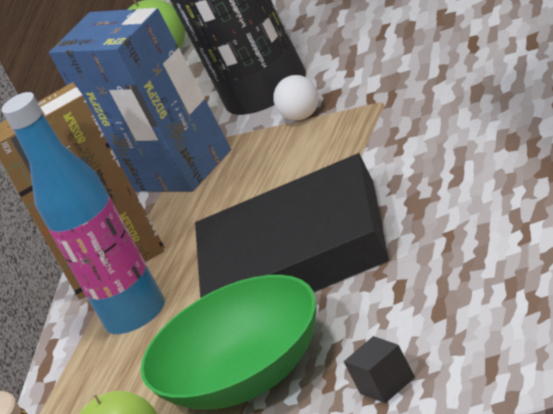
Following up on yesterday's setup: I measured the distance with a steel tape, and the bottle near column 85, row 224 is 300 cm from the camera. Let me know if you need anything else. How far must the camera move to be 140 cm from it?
160 cm
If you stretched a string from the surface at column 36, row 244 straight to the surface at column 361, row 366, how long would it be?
155 cm
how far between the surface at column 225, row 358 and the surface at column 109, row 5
414 cm
